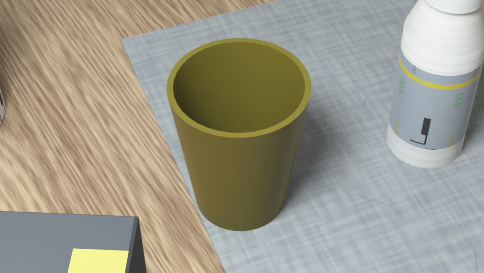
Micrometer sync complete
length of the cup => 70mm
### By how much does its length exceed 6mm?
64mm.

